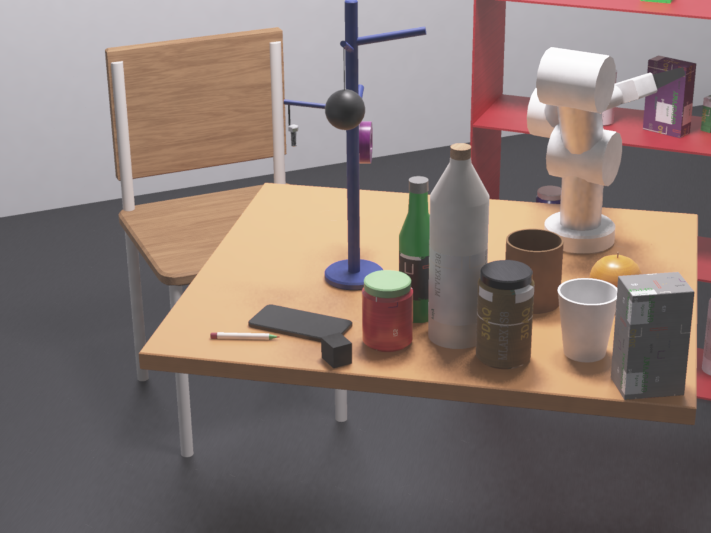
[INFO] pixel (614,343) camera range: 2.06 meters.
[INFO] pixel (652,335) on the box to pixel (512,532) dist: 1.09 meters.
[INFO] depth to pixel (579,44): 5.12 meters.
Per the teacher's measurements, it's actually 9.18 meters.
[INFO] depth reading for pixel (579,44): 9.18 meters.
